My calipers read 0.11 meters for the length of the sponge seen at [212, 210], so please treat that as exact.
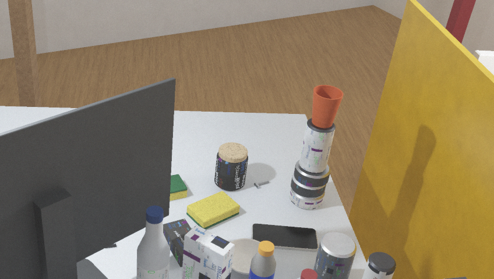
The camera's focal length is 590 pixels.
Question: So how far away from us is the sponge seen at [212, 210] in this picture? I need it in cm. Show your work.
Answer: True size = 11.0 cm (given)
Opposite edges: (192, 219), (234, 201)
Size in the image = √((234 − 192)² + (219 − 201)²) = 46 px
Distance = focal length × true size ÷ size in the image = 590 × 11.0 ÷ 46 = 141.1 cm
